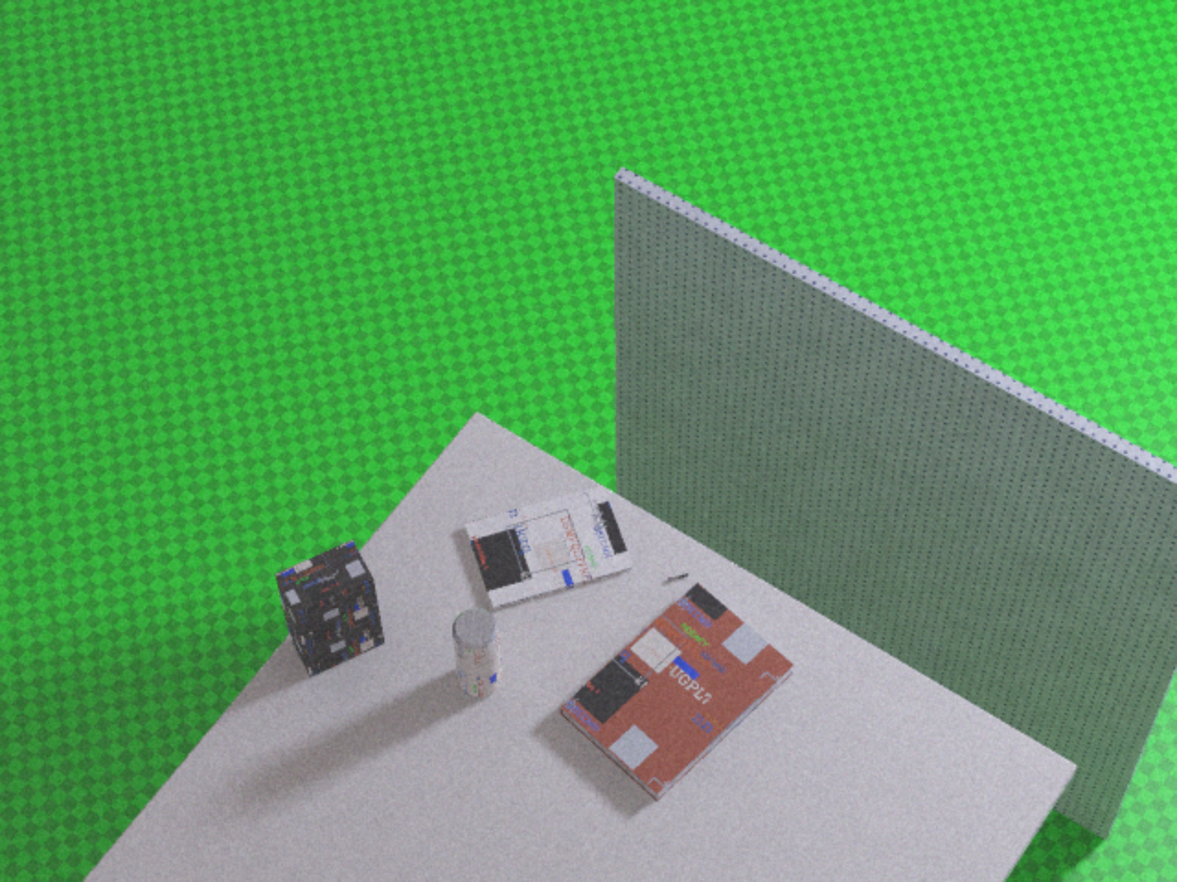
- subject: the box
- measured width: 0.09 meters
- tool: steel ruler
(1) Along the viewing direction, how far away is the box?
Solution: 2.44 meters
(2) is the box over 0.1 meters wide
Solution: nope
